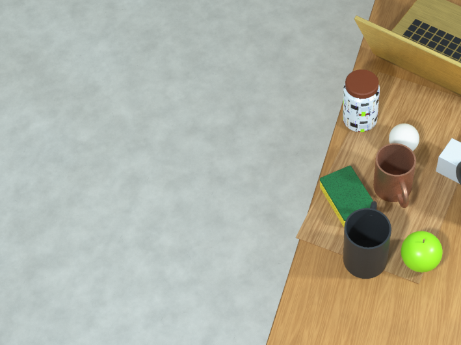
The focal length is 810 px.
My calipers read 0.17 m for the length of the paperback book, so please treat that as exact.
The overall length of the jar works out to 0.12 m.
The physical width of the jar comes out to 0.06 m.
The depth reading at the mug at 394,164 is 1.49 m.
